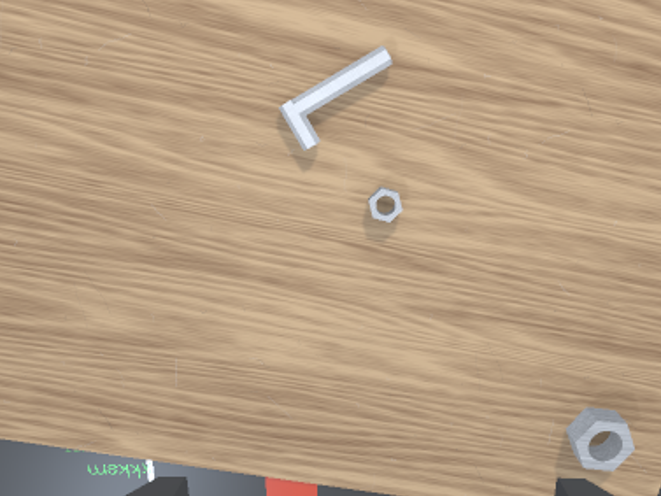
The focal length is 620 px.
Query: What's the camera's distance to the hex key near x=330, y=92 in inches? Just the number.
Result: 12.4
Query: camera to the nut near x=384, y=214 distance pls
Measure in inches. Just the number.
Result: 13
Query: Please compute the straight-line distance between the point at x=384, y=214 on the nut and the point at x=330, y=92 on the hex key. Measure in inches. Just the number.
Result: 2.7
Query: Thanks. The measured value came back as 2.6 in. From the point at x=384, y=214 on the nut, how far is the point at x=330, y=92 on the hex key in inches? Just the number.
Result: 2.6
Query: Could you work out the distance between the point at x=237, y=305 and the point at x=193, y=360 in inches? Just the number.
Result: 1.6
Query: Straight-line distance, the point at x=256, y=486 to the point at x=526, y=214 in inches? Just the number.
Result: 8.8
